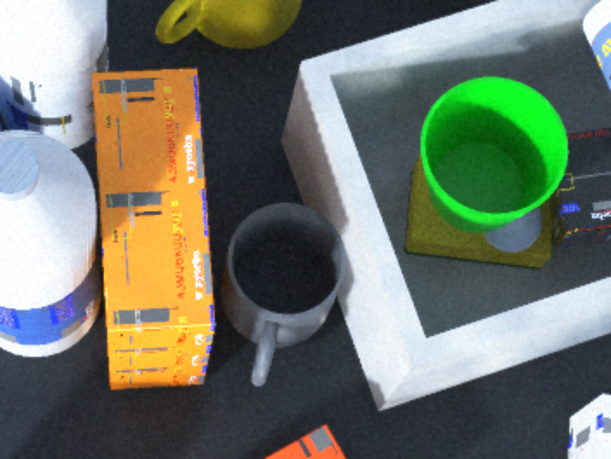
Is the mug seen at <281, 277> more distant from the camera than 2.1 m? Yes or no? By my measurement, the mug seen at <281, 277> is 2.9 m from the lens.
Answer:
Yes
